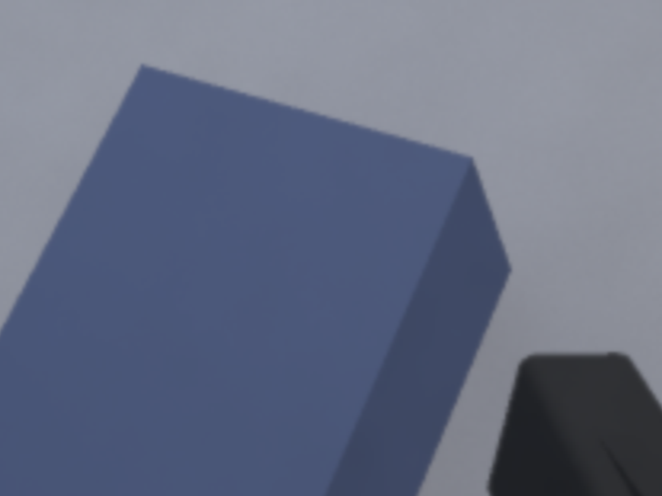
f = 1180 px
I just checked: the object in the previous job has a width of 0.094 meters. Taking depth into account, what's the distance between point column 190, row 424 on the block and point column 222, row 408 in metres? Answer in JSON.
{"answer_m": 0.004}
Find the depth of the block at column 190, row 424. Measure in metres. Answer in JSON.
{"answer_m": 0.13}
